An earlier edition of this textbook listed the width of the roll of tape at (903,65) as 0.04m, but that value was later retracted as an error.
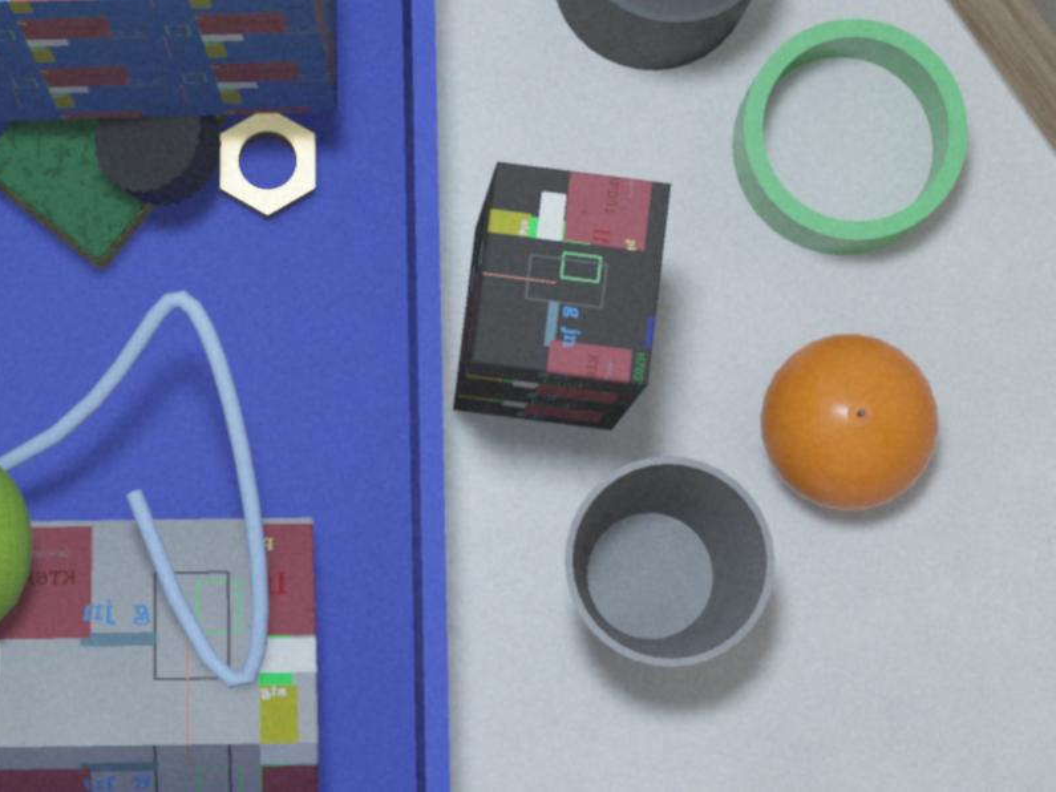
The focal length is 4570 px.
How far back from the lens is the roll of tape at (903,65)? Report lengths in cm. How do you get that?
Real size ~ 9.7 cm
Opposite edges: (764, 220), (933, 51)
Size in the image = sqrt((933 - 764)**2 + (220 - 51)**2) = 239 px
Distance = focal length * real size / size in the image = 4570 * 9.7 / 239 = 185.5 cm
